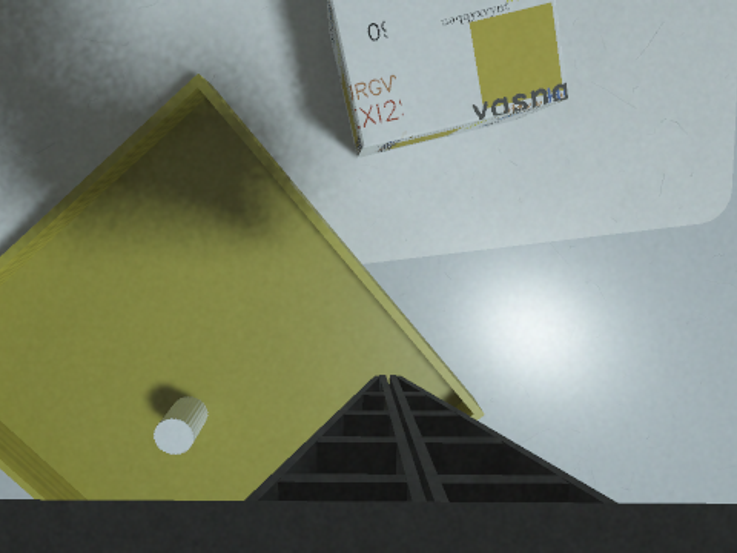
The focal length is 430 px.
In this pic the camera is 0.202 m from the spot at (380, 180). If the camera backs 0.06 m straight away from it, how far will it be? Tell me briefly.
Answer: That comes to 0.262 m.
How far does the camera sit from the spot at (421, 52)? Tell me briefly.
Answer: 0.147 m.
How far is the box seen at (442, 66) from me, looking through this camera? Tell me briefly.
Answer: The camera is 0.148 m from the box seen at (442, 66).
